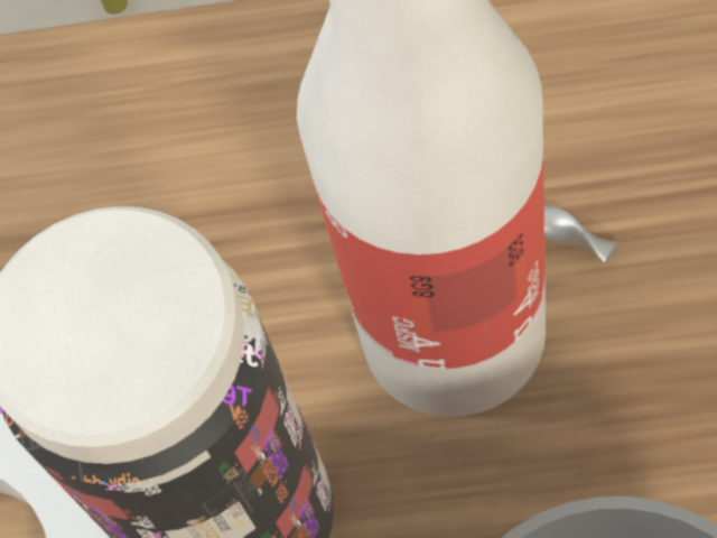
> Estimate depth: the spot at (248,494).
Roughly 36.8 centimeters
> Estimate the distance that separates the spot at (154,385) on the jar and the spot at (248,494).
Roughly 6 centimeters
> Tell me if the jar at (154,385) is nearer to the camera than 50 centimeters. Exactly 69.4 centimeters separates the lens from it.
No
